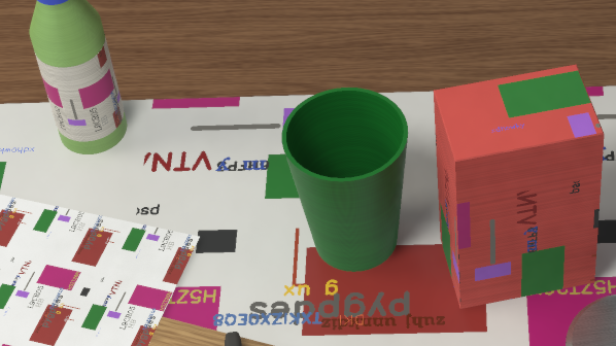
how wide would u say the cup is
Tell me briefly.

Somewhere near 0.076 m.

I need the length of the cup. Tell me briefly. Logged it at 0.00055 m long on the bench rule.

0.00055 m can't be right. It looks like about 0.127 m.

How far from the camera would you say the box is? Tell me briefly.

It's about 1.039 m away.

